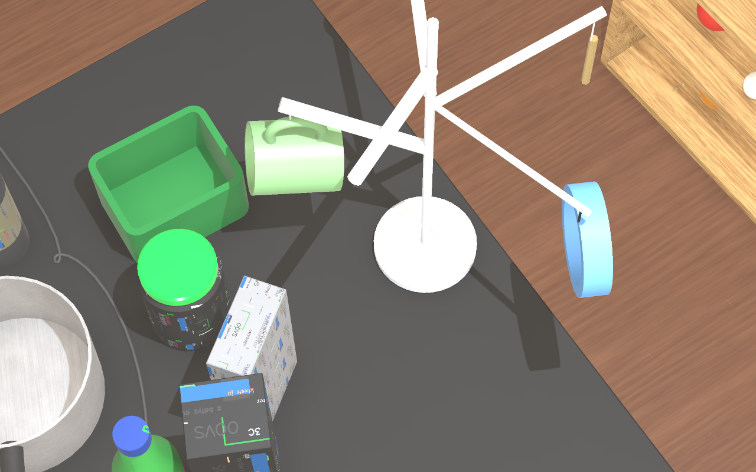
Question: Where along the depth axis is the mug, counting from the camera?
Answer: The depth of the mug is 1.54 m.

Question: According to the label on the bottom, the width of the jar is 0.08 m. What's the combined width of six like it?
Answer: That would be 0.48 m.

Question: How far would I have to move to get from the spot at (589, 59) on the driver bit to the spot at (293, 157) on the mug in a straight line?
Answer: Going straight from the spot at (589, 59) on the driver bit to the spot at (293, 157) on the mug covers 0.29 m.

